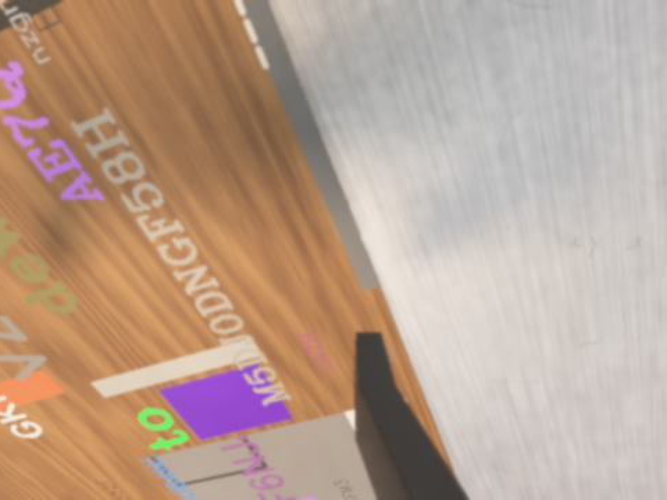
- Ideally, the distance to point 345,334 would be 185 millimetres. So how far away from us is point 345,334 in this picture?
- 166 millimetres or so.
